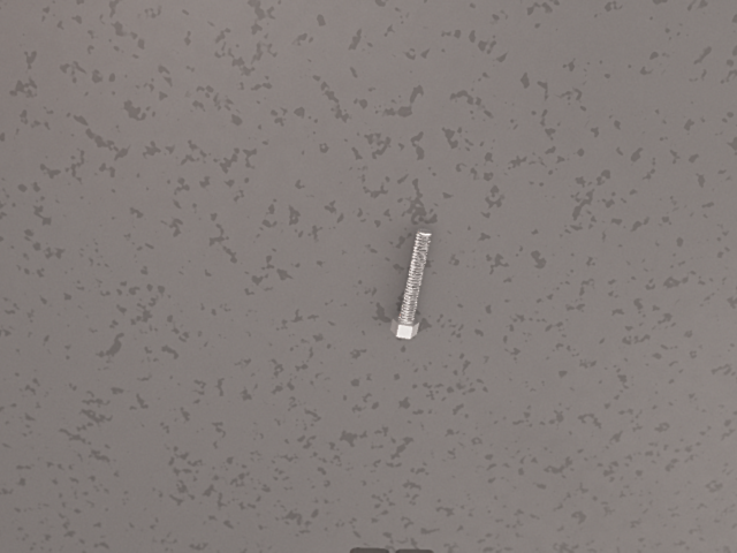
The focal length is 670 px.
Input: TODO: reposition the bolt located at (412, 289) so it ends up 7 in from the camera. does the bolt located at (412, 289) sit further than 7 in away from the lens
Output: yes
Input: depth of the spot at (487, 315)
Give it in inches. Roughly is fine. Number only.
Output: 9
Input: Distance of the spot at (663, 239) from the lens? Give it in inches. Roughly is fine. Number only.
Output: 8
